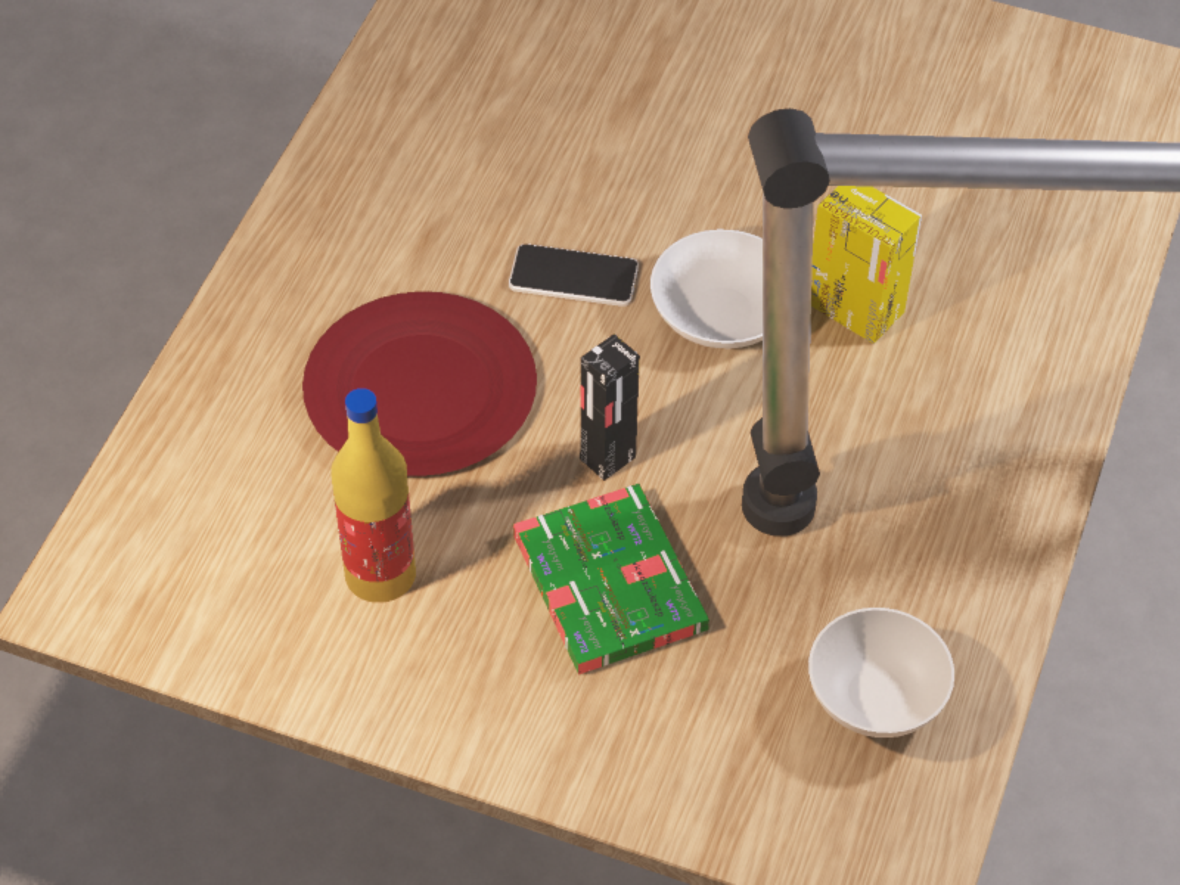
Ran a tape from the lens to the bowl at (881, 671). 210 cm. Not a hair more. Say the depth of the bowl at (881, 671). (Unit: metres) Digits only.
2.1
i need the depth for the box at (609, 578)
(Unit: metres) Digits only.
2.14
